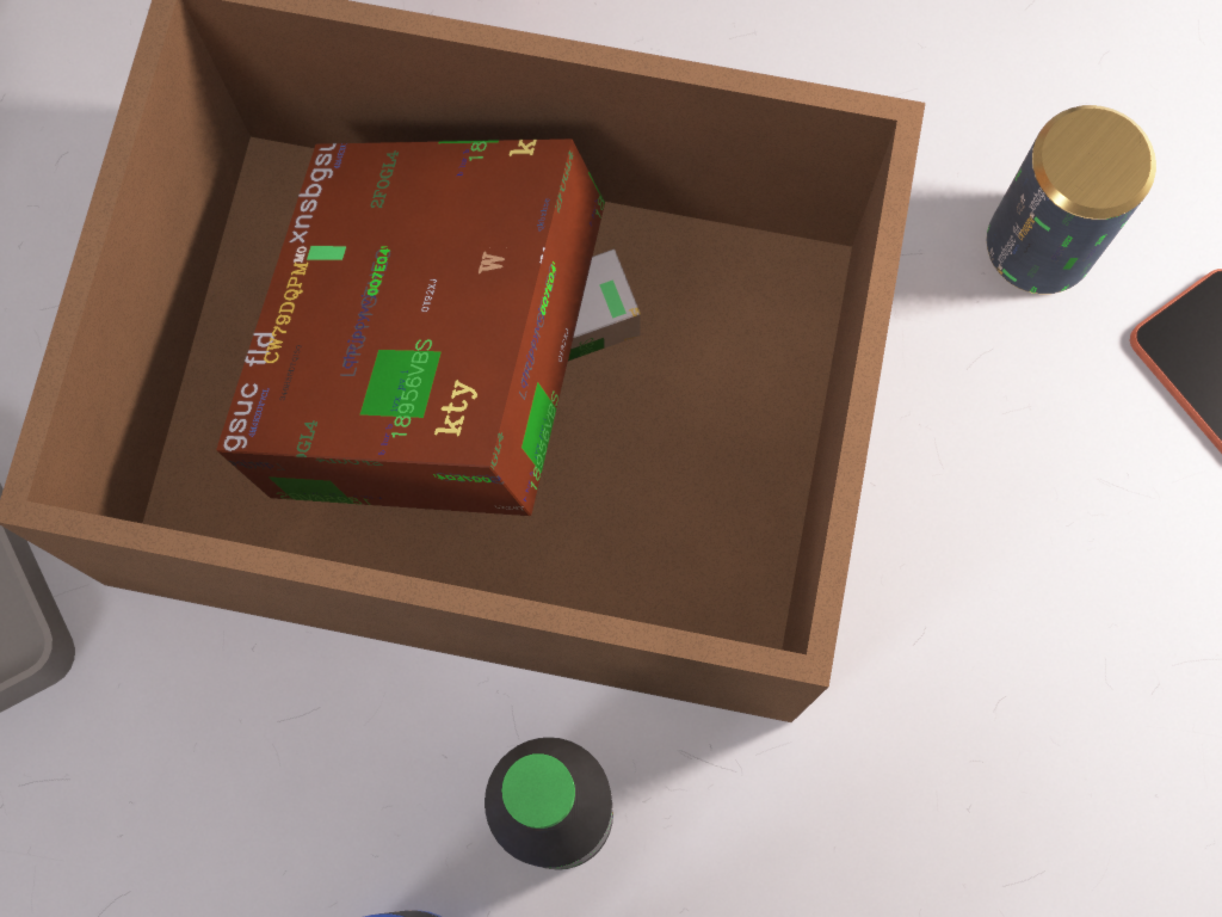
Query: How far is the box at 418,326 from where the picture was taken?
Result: Its depth is about 0.844 m.
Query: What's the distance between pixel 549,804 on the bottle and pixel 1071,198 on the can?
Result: My estimate is 0.43 m.
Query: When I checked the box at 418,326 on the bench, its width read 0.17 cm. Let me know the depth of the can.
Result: 0.857 m, roughly.
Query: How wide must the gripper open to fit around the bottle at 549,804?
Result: Approximately 0.059 m.
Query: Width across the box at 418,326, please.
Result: I think there's been a mix-up: it looks like 0.168 m, not 0.17 cm.
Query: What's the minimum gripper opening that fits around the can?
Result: My estimate is 0.065 m.
